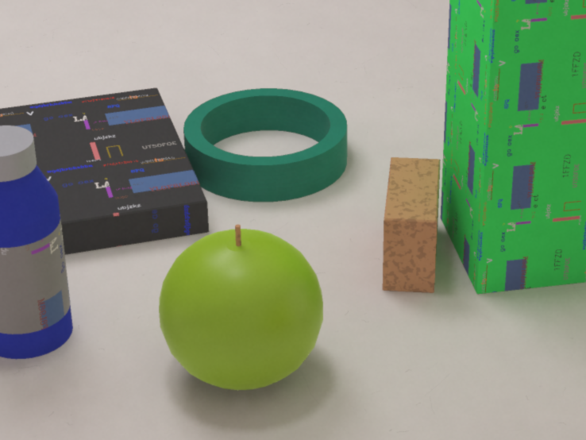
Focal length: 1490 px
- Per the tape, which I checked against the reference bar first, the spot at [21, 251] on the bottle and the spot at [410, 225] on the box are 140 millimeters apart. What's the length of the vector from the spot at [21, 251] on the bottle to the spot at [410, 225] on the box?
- Measured point to point, the spot at [21, 251] on the bottle and the spot at [410, 225] on the box are 140 millimeters apart.
